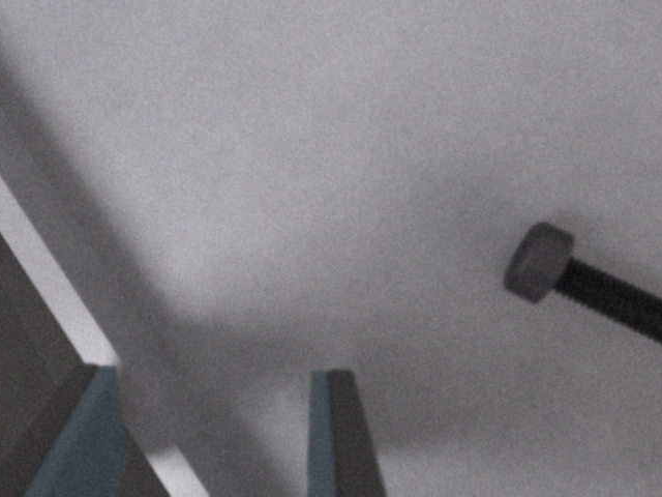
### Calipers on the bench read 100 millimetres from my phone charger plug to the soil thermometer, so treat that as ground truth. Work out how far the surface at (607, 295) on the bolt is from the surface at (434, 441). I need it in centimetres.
3.6 cm

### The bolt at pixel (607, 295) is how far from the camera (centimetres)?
7.8 cm

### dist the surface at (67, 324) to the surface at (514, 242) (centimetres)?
7.4 cm

